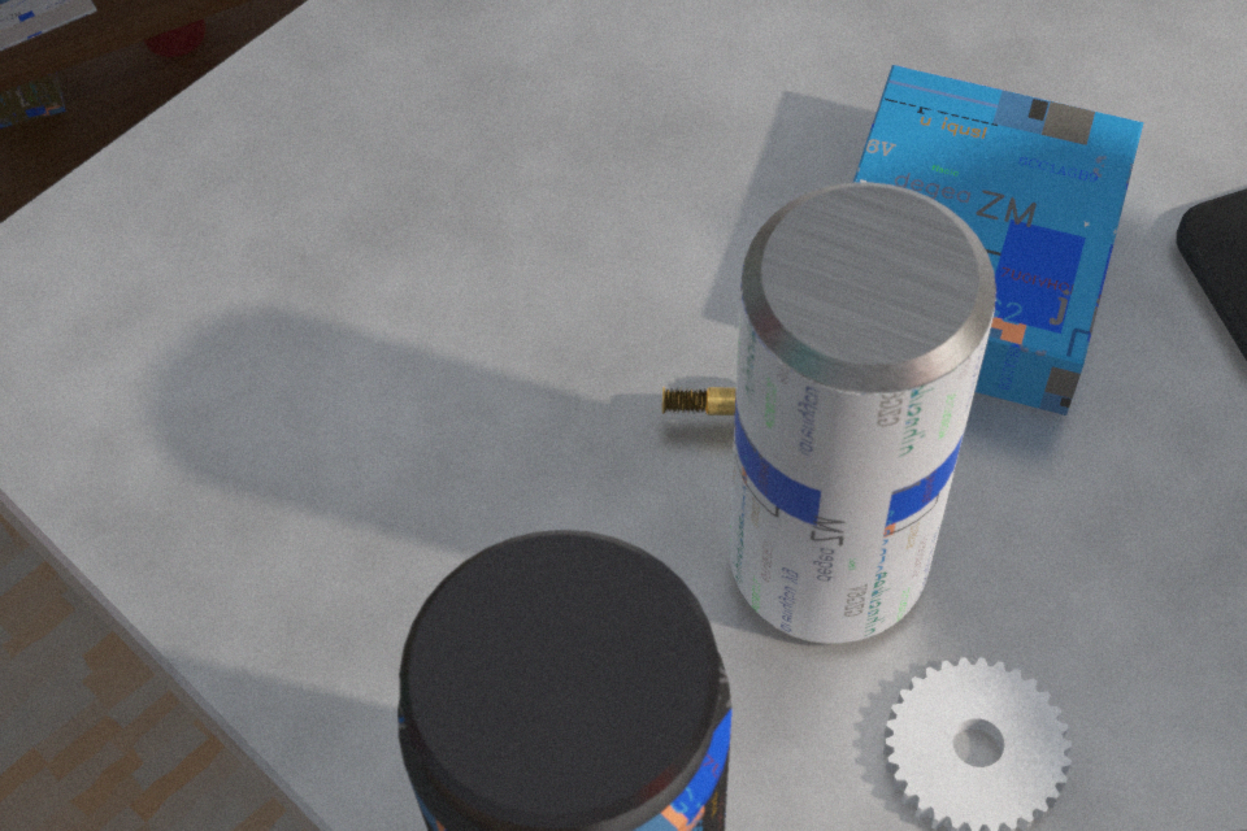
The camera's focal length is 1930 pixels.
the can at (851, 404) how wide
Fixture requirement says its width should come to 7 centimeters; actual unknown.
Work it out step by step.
Depth ≈ 42.4 cm
Endpoints: (737, 384), (961, 440)
Apparent size = sqrt((961 - 737)^2 + (440 - 384)^2) = 231 px
Actual size = depth * apparent size / focal length = 42.4 * 231 / 1930 = 5.1 cm
